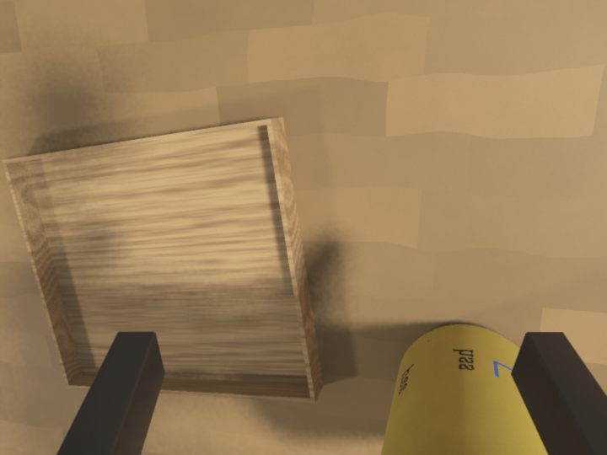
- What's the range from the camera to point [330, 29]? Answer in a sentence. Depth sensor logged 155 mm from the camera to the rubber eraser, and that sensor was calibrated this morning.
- The depth is 216 mm.
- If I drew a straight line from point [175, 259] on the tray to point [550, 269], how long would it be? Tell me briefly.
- Close to 193 mm.
